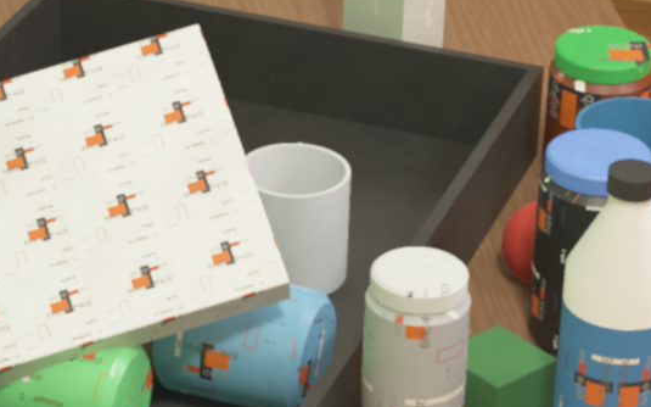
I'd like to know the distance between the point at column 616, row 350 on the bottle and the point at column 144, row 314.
about 0.29 m
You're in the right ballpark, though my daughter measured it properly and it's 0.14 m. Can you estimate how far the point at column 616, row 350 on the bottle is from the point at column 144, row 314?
0.14 m
